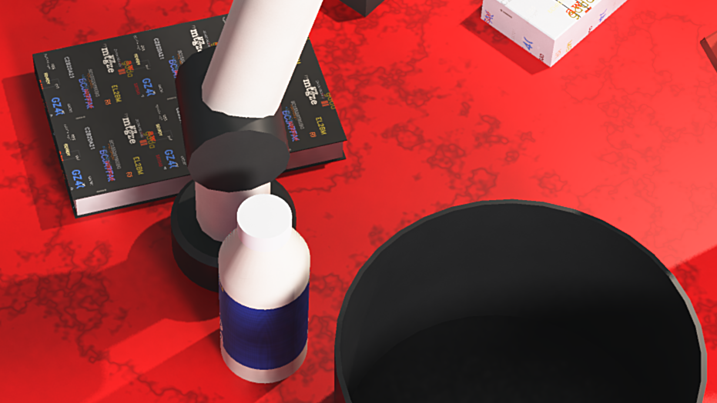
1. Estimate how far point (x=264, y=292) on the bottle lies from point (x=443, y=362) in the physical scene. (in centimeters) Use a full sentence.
A straight line from point (x=264, y=292) on the bottle to point (x=443, y=362) would be 14 centimeters long.
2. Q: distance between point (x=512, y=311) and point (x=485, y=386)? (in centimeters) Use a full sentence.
The Euclidean distance from point (x=512, y=311) to point (x=485, y=386) measures 5 centimeters.
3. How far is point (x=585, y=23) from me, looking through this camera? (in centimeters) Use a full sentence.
Relative to the camera, point (x=585, y=23) sits at a depth of 151 centimeters.
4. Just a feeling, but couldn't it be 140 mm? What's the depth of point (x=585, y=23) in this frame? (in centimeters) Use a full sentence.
Measured from the camera, point (x=585, y=23) is 151 centimeters away.
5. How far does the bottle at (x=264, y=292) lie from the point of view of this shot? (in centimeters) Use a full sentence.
The camera sees the bottle at (x=264, y=292) at a depth of 128 centimeters.
